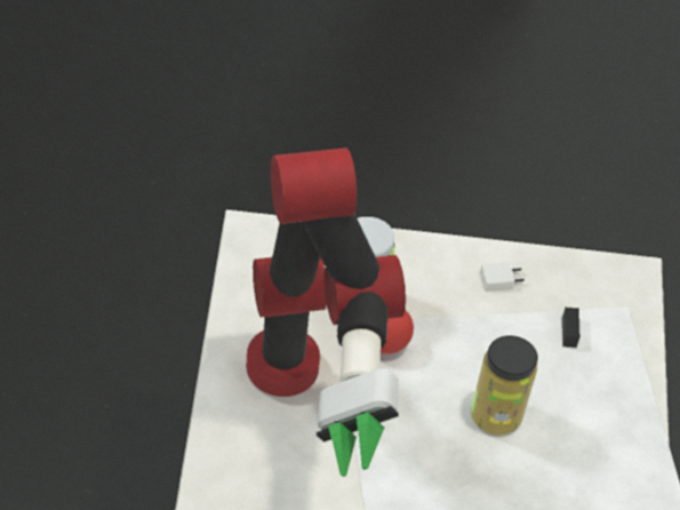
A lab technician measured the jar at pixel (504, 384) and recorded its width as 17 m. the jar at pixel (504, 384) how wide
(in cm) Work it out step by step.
17 m can't be right, so I'll go by the picture.
Depth ≈ 198.3 cm
Opposite edges: (479, 378), (530, 391)
Apparent span = √((530 − 479)² + (391 − 378)²) = 53 px
Focal length ≈ 1610 px
Real span = depth × apparent span ÷ focal length = 198.3 × 53 ÷ 1610 = 6.5 cm
